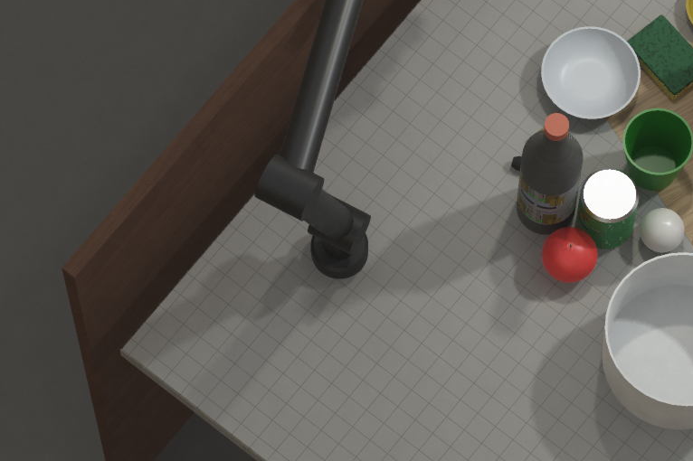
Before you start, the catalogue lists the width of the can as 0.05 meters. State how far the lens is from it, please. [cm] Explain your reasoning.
Actual size ≈ 5.0 cm, as given
Edge pixels: (579, 203), (635, 213)
Size in the image = √((635 - 579)² + (213 - 203)²) = 57 px
Focal length ≈ 3890 px
Distance from the camera = focal length × actual size / size in the image = 3890 × 5.0 / 57 = 341.2 cm
